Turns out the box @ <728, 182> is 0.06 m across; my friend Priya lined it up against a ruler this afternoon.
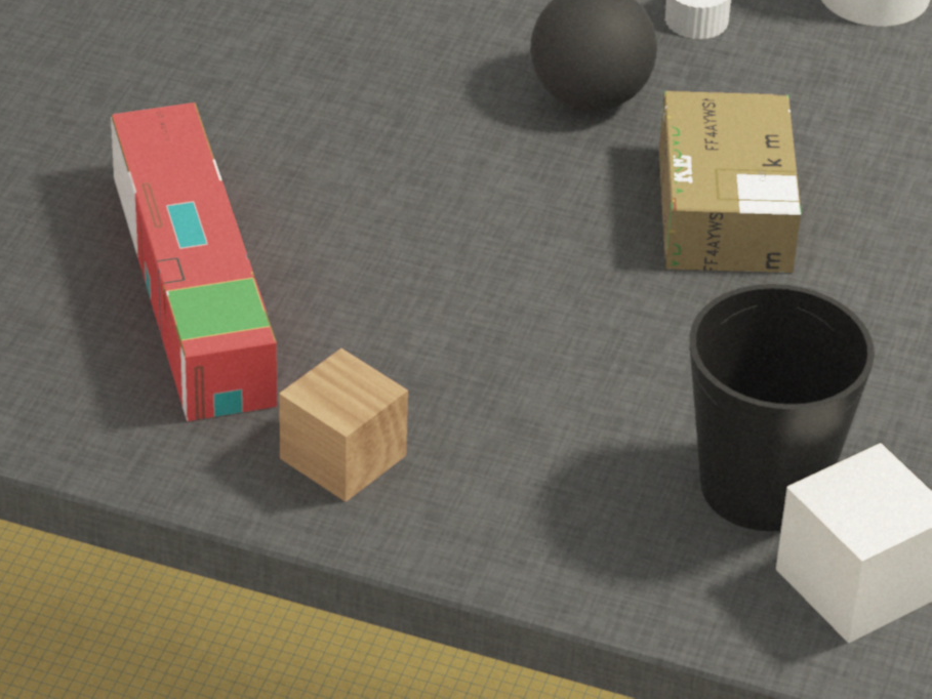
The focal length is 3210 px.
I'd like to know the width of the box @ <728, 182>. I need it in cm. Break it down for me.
True span ≈ 6.0 cm, as given
Answer: 6.0 cm
